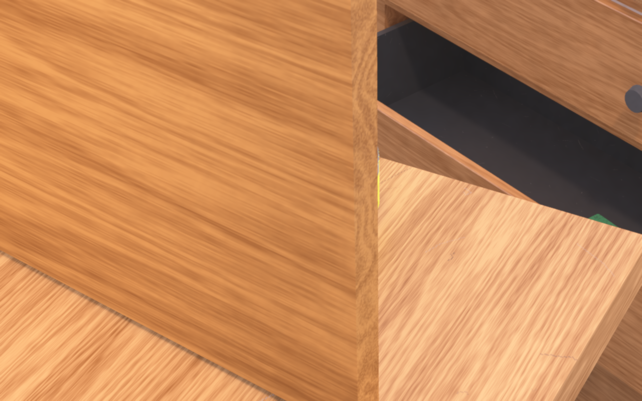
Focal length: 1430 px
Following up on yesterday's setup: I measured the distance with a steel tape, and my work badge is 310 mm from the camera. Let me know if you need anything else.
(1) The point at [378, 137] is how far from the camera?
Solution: 1560 mm.
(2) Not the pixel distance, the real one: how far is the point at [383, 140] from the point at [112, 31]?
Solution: 1040 mm.
